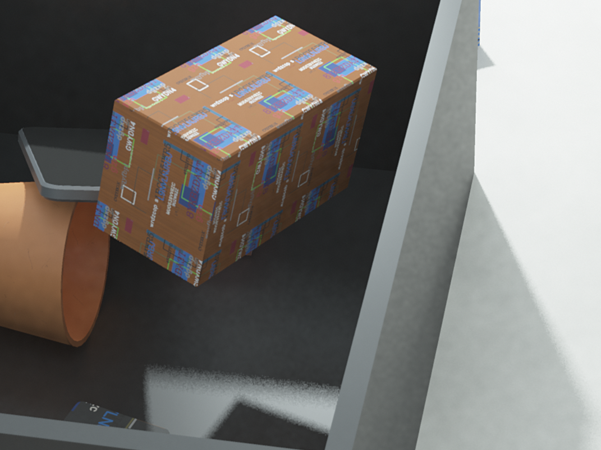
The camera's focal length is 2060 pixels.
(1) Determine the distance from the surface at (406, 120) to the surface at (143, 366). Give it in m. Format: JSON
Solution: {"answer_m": 0.215}
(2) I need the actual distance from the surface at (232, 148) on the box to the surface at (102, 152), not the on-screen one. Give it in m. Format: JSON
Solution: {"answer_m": 0.185}
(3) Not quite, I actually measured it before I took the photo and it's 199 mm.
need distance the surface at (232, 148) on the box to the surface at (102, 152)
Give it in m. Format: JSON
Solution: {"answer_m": 0.199}
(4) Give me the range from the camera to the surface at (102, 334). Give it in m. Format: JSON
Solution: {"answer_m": 1.183}
